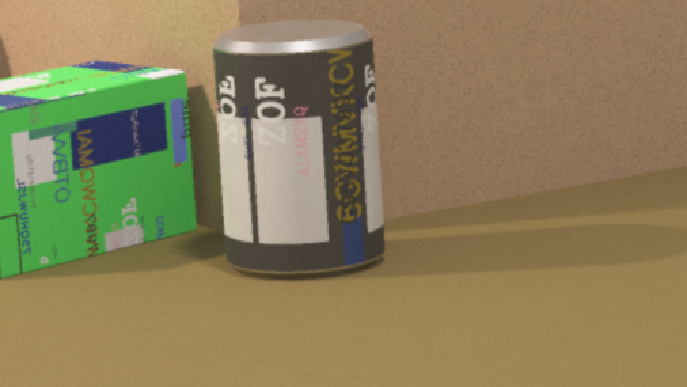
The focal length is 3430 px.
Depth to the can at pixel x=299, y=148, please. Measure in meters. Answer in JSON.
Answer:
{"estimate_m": 1.55}
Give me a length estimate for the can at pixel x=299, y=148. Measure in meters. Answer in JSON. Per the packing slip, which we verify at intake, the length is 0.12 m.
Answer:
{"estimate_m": 0.12}
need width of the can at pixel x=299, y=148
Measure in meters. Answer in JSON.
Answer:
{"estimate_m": 0.07}
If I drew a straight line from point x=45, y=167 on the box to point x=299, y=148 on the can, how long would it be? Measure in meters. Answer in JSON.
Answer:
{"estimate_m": 0.13}
